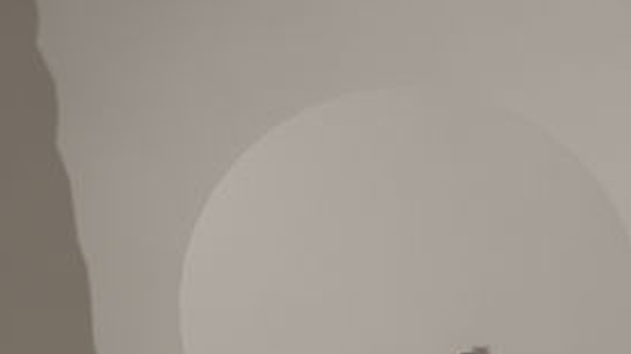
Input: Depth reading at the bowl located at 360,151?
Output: about 174 millimetres
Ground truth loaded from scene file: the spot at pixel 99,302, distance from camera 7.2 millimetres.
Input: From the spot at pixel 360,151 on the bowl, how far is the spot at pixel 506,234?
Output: about 28 millimetres
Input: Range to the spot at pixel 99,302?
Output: That 7.2 millimetres doesn't fit this picture. I'd estimate 180 millimetres.
